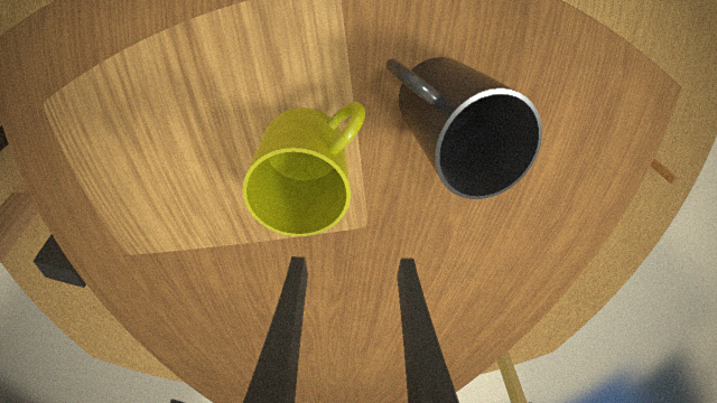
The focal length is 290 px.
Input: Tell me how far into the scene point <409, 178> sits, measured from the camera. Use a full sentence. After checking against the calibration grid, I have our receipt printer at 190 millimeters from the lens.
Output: Relative to the camera, point <409, 178> sits at a depth of 318 millimeters.
